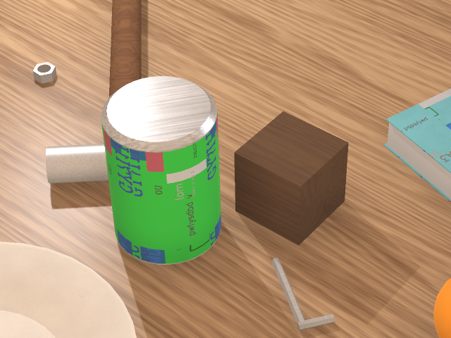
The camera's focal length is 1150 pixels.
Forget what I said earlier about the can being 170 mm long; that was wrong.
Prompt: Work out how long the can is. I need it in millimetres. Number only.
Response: 126

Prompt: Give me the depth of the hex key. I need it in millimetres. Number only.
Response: 744

